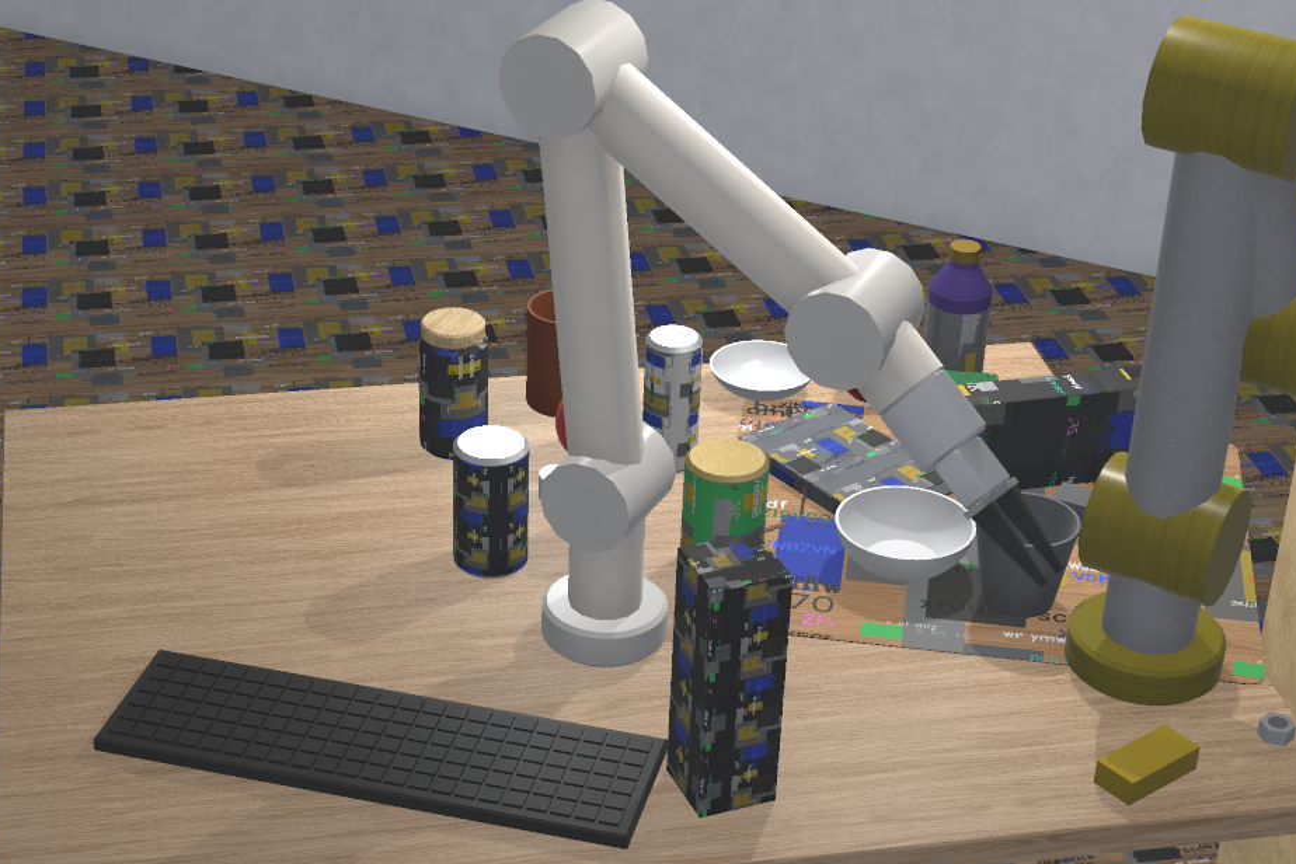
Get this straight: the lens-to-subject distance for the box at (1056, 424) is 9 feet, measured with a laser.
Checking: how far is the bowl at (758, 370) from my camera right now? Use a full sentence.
Seen from the camera, the bowl at (758, 370) lies at a depth of 9.8 feet.

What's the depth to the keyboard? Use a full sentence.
The camera is separated from the keyboard by 7.6 feet.

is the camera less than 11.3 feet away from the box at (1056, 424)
Yes.

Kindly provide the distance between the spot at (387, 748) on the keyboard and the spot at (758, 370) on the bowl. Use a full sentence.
Measured point to point, the spot at (387, 748) on the keyboard and the spot at (758, 370) on the bowl are 2.8 feet apart.

